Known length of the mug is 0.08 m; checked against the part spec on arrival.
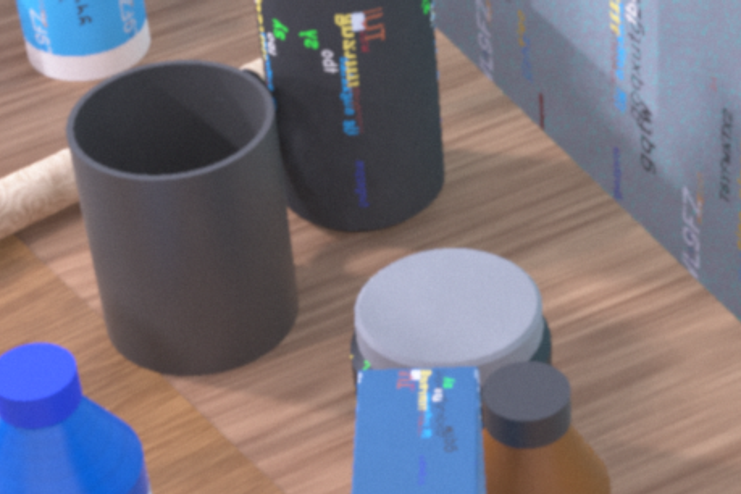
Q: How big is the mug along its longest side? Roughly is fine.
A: It's 0.08 m, as stated.
